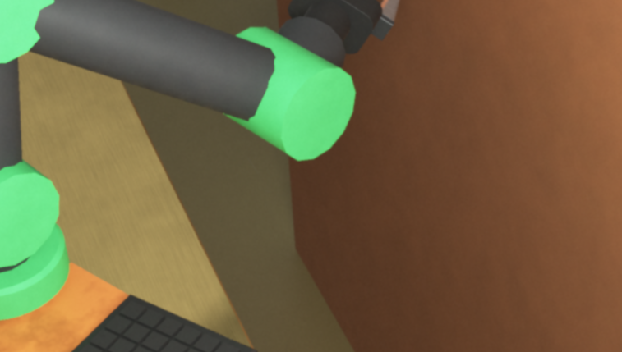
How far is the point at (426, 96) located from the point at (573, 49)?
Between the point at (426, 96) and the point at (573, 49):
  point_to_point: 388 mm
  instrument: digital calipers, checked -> 388 mm.
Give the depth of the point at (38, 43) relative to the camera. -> 1022 mm.
